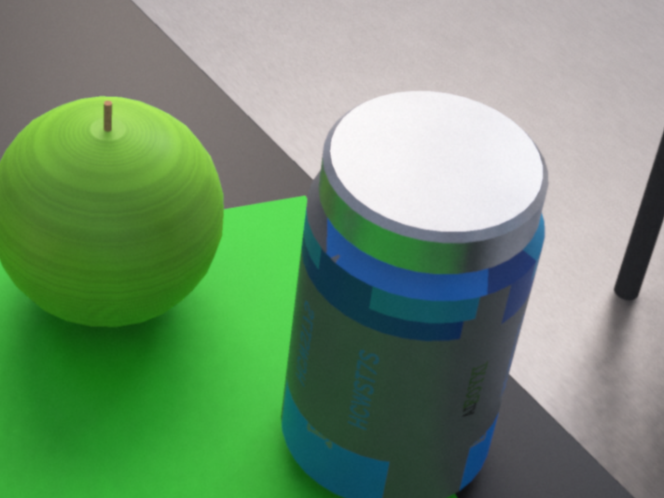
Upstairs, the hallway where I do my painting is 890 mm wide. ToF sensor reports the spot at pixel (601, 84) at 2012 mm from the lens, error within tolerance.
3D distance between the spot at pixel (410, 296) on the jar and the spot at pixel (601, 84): 1651 mm
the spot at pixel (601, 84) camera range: 2012 mm
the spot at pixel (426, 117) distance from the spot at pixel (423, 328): 58 mm
